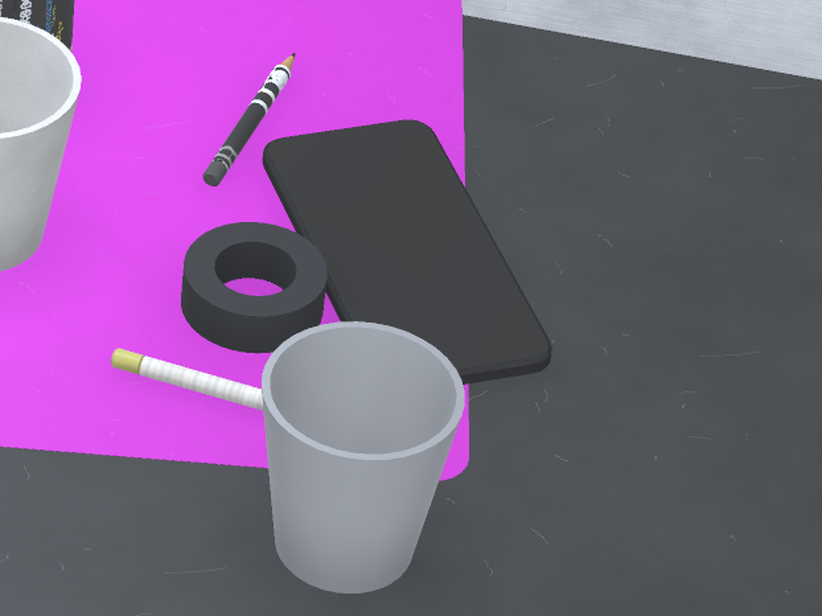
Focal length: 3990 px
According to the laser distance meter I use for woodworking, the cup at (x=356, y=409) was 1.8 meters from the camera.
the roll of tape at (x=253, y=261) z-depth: 1.9 meters
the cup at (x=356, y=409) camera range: 1.8 meters
